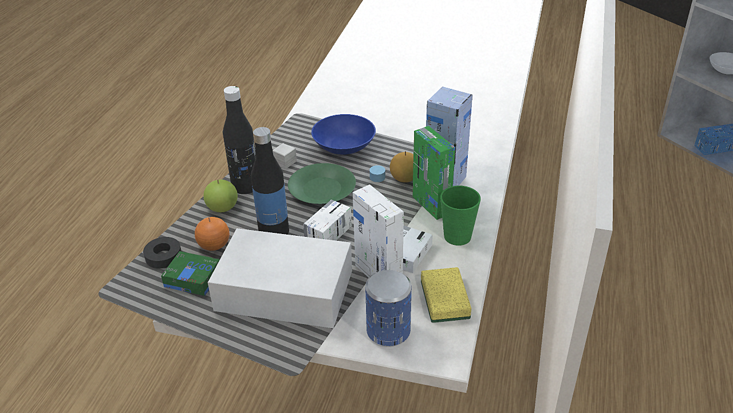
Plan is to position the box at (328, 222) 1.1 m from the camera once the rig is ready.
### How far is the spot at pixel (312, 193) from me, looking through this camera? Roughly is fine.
Approx. 1.6 m.

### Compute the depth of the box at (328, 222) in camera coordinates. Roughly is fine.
Approx. 1.4 m.

